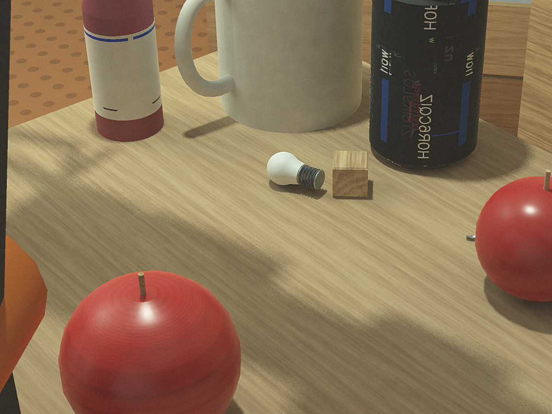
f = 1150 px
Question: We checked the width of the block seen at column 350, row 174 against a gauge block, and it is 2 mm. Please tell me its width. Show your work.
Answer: 2 mm can't be right, so I'll go by the picture.
Distance from the camera ≈ 64.4 cm
Edge pixels: (332, 173), (367, 174)
Span in the image = √((367 - 332)² + (174 - 173)²) = 35 px
Actual span = distance from the camera × span in the image / focal length = 64.4 × 35 / 1150 = 2.0 cm
